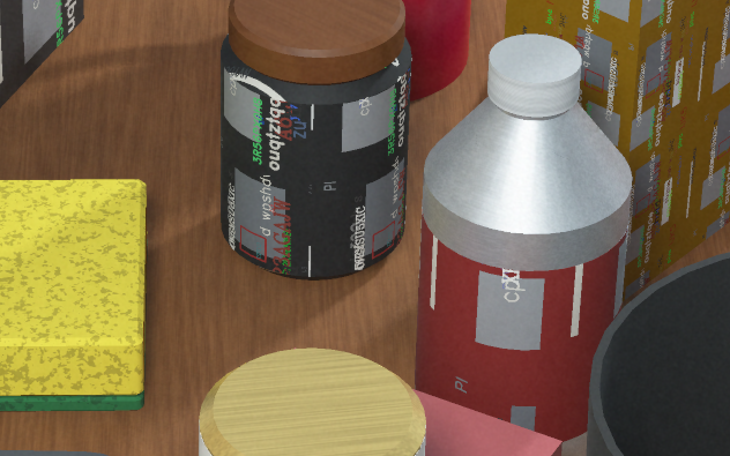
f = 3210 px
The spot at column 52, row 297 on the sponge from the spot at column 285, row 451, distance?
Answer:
~231 millimetres
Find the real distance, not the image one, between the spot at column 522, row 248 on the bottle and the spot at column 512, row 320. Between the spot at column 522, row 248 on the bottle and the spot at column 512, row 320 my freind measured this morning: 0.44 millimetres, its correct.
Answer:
It looks closer to 29 millimetres, so I'd double-check that 0.44 millimetres.
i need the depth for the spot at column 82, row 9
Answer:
Looks like 1334 millimetres.
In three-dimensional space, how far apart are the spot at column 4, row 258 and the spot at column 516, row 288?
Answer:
~201 millimetres
